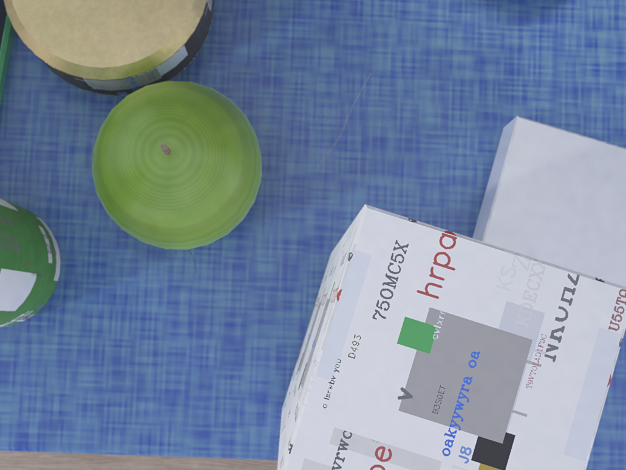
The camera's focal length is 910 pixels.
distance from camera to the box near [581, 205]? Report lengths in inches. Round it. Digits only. 15
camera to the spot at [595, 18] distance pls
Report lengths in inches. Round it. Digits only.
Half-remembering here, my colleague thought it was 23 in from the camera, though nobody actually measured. 16
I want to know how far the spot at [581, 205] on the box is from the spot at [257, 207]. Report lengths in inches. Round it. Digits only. 5
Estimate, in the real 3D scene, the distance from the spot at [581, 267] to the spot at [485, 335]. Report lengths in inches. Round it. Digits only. 7
